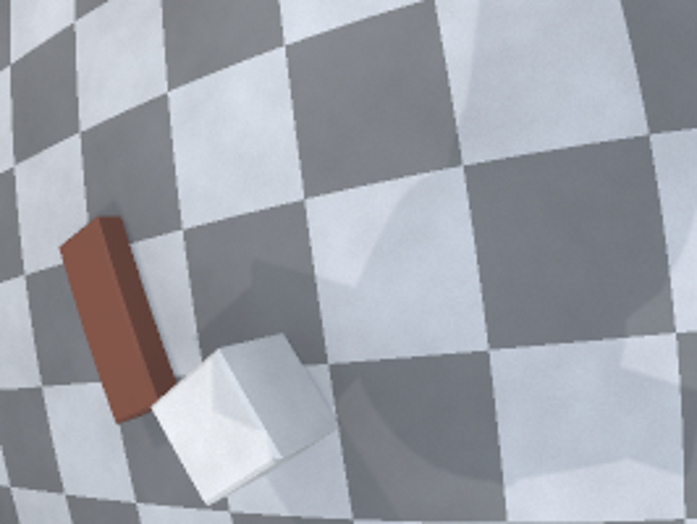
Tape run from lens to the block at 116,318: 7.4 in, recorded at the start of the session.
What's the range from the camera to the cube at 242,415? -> 5.7 in
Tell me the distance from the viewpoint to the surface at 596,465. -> 5.3 in
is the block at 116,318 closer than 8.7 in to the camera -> yes
